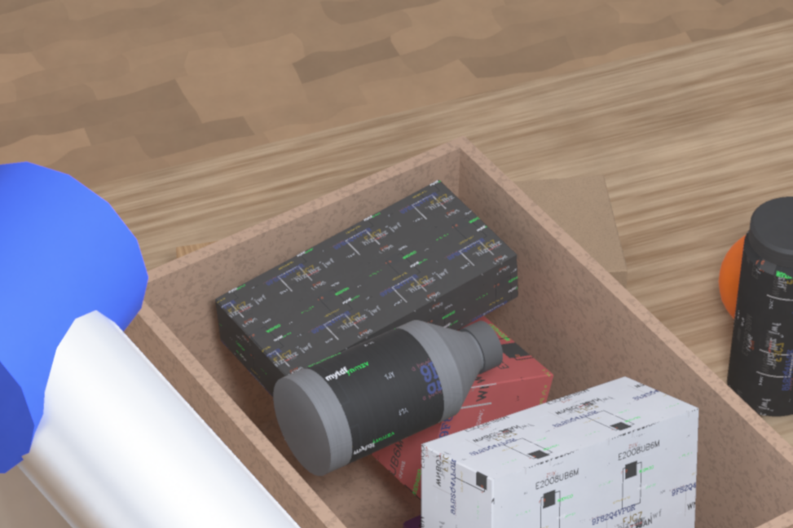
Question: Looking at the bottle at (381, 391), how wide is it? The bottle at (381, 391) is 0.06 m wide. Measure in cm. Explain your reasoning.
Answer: Real size: about 6.0 cm (your figure)
Answer: 6.0 cm
